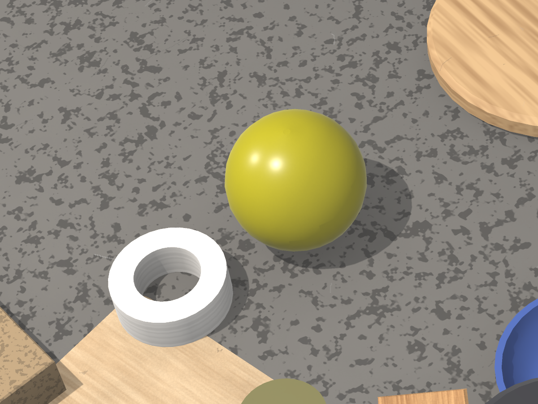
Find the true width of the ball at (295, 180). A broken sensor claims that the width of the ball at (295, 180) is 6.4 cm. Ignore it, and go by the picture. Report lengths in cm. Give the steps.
Distance from the camera ≈ 72.2 cm
Opposite edges: (225, 180), (366, 180)
Size in pixels = 366 - 225 = 141 px
Focal length ≈ 1560 px
Actual size = distance from the camera × size in pixels / focal length = 72.2 × 141 / 1560 = 6.5 cm
